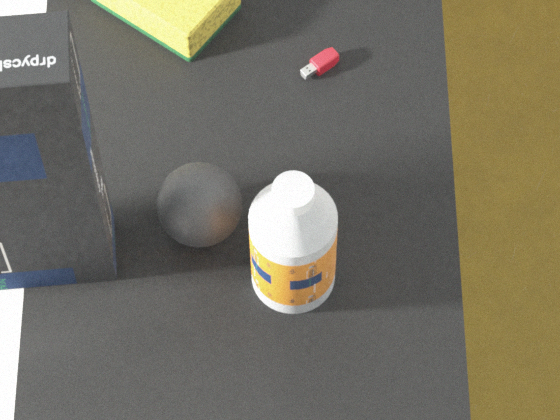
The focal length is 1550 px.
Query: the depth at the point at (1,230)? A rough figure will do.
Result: 112cm
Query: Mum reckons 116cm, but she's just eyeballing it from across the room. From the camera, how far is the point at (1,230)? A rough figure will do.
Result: 112cm
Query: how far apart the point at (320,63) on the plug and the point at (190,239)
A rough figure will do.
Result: 21cm
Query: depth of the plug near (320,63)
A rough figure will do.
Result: 129cm
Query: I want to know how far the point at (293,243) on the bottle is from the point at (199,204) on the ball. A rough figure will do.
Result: 10cm
